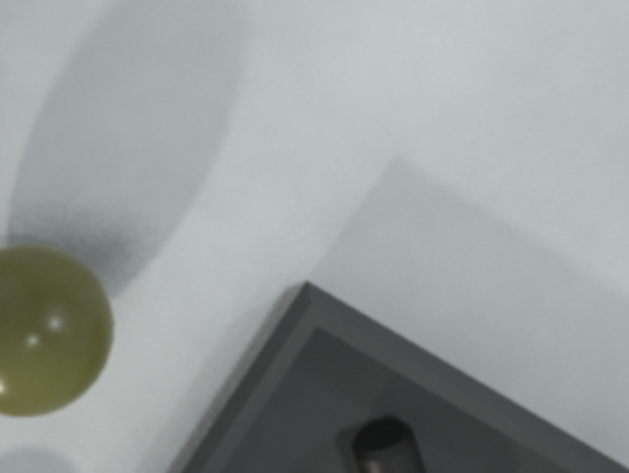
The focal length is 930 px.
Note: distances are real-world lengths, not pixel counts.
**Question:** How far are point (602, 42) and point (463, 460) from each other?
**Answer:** 6.2 inches.

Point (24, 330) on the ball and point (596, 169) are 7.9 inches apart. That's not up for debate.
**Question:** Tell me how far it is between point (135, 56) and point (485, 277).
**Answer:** 5.7 inches.

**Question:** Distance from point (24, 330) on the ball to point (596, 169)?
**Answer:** 7.9 inches.

